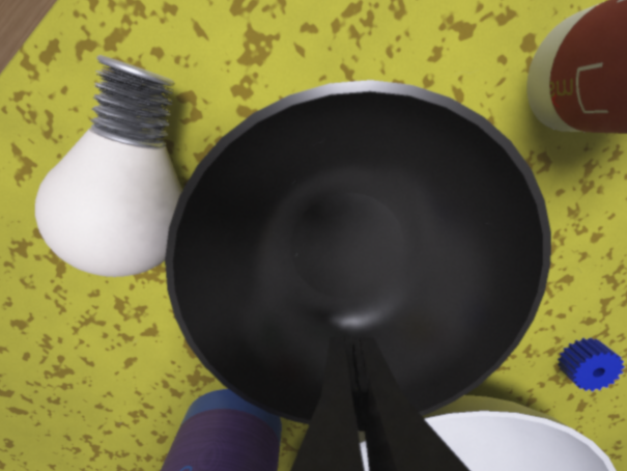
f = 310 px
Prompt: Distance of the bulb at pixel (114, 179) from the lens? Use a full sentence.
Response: The bulb at pixel (114, 179) is at a depth of 113 mm.

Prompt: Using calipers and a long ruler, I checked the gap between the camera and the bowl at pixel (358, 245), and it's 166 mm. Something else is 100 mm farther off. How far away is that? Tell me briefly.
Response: Going by the figure you gave, it's 266 mm.

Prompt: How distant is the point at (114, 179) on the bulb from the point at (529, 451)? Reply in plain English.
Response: Straight-line distance, the point at (114, 179) on the bulb to the point at (529, 451): 288 mm.

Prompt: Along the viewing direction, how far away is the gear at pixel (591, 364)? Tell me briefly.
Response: The gear at pixel (591, 364) sits 180 mm from the camera.

